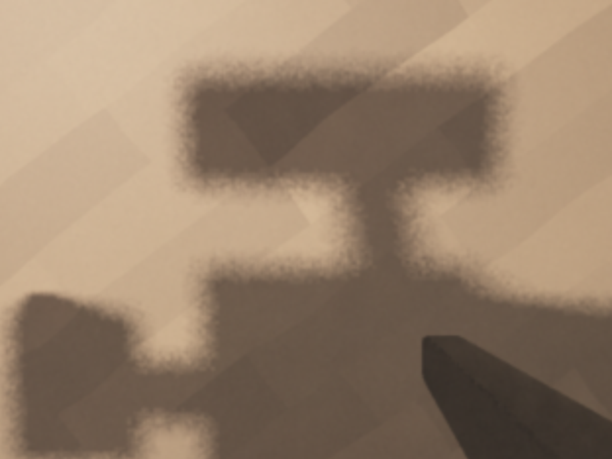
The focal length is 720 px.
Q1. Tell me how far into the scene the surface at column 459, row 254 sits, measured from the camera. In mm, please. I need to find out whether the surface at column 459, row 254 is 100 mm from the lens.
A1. 169

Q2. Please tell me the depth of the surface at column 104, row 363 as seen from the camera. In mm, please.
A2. 161

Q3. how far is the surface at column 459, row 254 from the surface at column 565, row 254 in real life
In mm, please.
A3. 24

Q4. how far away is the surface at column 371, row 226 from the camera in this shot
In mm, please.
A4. 164

